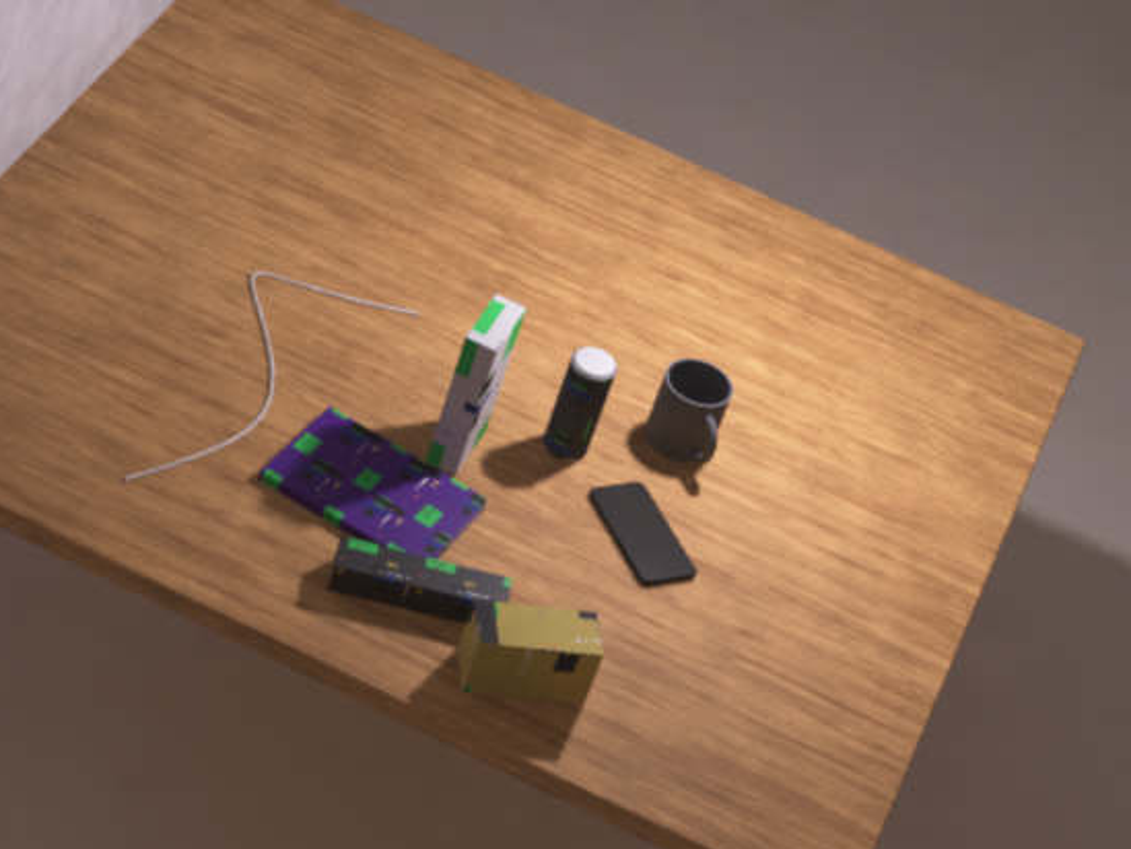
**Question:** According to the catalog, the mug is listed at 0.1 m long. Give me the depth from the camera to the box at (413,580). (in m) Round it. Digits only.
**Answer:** 2.6

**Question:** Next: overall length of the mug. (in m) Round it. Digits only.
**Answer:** 0.1

